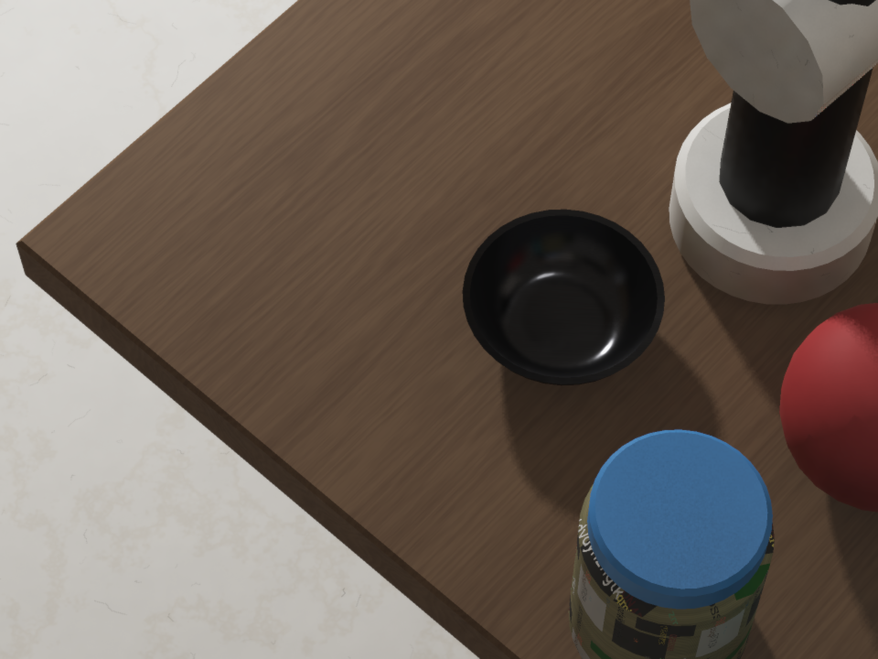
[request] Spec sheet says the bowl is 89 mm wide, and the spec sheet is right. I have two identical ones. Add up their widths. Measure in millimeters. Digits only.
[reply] 178
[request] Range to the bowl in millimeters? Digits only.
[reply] 1074
